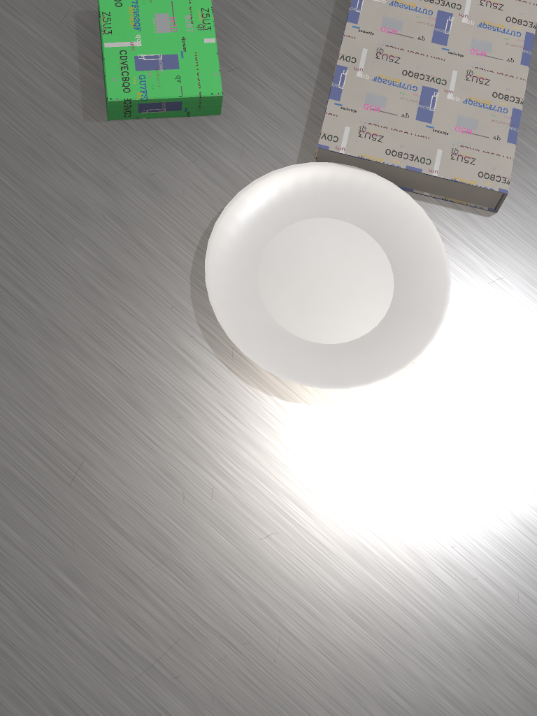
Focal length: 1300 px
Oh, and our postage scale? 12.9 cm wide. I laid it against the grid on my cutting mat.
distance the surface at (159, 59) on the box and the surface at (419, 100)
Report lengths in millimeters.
about 174 mm

